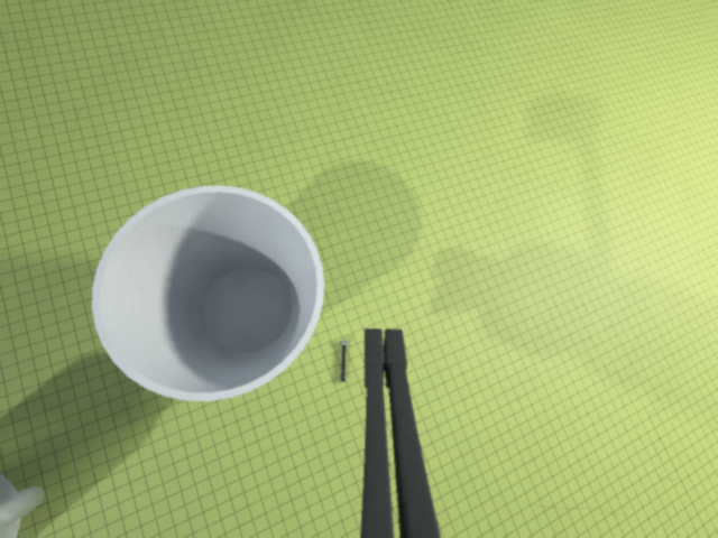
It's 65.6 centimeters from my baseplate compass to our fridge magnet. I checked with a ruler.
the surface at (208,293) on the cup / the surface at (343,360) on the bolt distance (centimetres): 10.4
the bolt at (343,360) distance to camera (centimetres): 23.1
